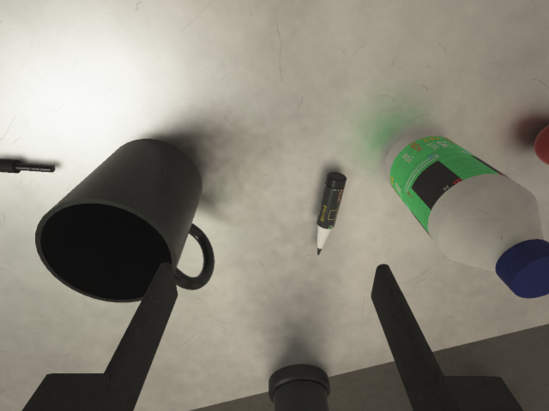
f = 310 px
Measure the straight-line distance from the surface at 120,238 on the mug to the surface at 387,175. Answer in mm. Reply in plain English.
The distance from the surface at 120,238 on the mug to the surface at 387,175 is 242 mm.
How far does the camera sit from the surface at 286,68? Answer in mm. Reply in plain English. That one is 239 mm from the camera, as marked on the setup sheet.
Seen from the camera, the surface at 286,68 lies at a depth of 239 mm.
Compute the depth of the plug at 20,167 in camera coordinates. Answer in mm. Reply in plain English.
The camera sees the plug at 20,167 at a depth of 264 mm.
